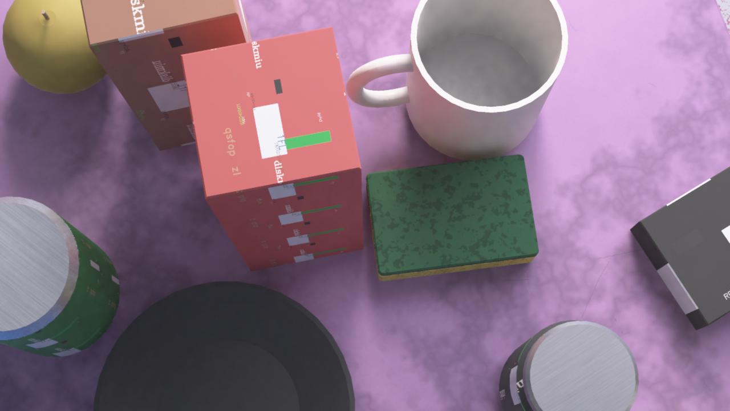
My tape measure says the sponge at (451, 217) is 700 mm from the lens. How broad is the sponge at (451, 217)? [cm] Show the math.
Depth = 70.0 cm (as stated)
Edges: (445, 163), (459, 271)
Apparent size = √((459 − 445)² + (271 − 163)²) = 109 px
Focal length ≈ 1190 px
Actual size = depth × apparent size ÷ focal length = 70.0 × 109 ÷ 1190 = 6.4 cm
